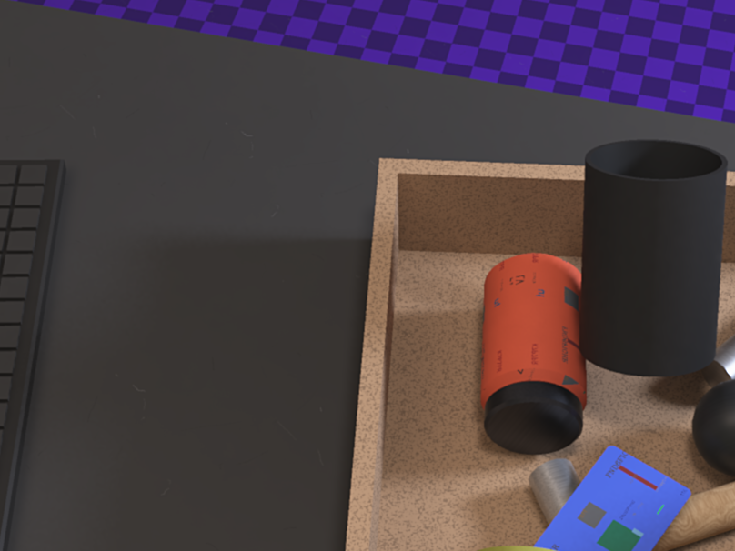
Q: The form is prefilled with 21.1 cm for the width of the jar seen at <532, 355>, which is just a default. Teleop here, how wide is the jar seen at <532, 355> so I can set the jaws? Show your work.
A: Distance: about 100.1 cm
Edges: (482, 353), (580, 353)
Span in pixels = 580 - 482 = 98 px
Focal length: about 1750 px
True span = distance * span in pixels / focal length = 100.1 * 98 / 1750 = 5.6 cm
